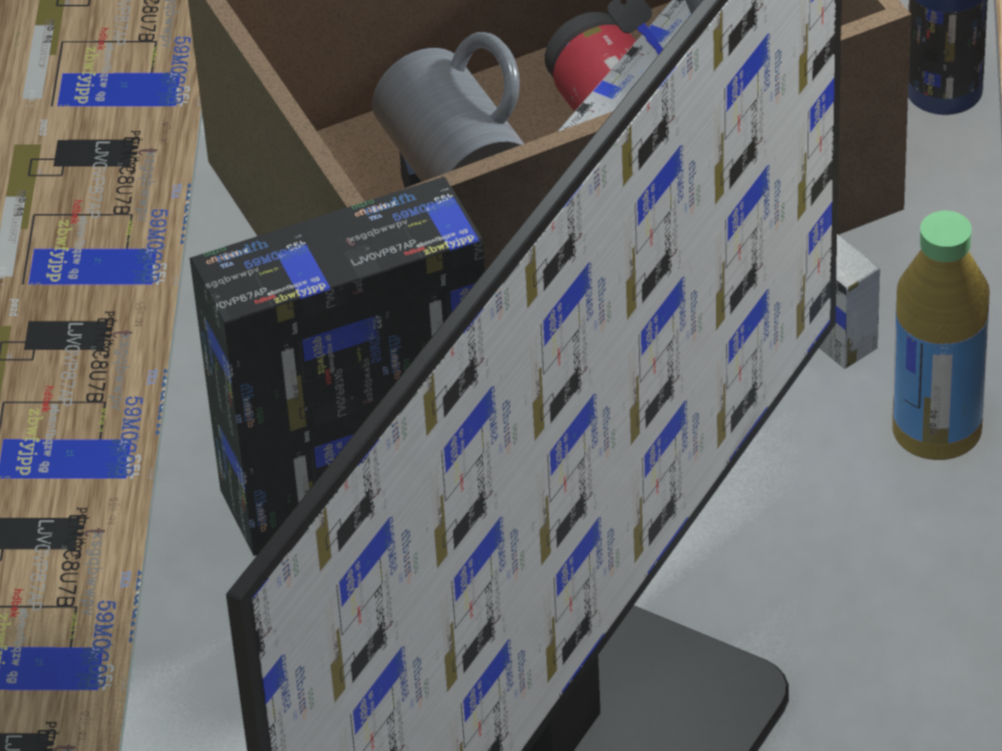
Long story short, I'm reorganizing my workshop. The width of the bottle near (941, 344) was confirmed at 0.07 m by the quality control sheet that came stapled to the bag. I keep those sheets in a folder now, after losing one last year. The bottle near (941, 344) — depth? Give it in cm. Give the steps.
Real span = 7.0 cm, as given
Opposite edges: (894, 333), (986, 337)
Span in pixels = √((986 − 894)² + (337 − 333)²) = 92 px
Focal length ≈ 4350 px
Depth = focal length × real span ÷ span in pixels = 4350 × 7.0 ÷ 92 = 331.0 cm
